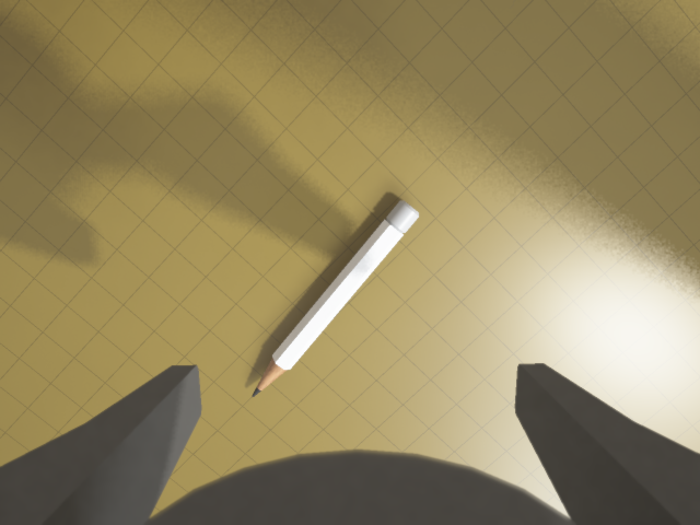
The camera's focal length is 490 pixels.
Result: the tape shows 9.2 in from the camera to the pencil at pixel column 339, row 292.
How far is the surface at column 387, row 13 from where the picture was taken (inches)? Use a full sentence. The range from the camera to the surface at column 387, row 13 is 8.5 in.
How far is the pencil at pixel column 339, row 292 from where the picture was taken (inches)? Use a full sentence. The pencil at pixel column 339, row 292 is at a depth of 9.2 in.
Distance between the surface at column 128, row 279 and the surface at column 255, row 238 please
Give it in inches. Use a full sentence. Measured in 3D, the distance from the surface at column 128, row 279 to the surface at column 255, row 238 is 2.6 in.
